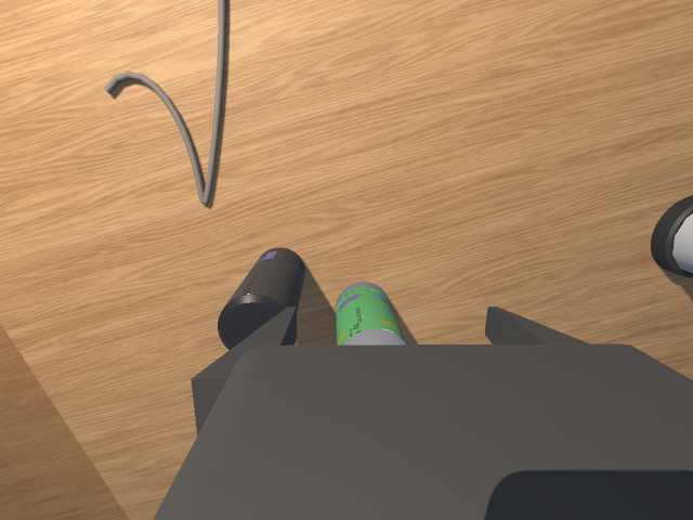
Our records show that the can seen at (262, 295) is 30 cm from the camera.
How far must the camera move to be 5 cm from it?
25 cm
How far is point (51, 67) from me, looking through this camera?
38.4 cm
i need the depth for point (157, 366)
50.5 cm
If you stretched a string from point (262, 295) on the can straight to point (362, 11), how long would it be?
33.9 cm
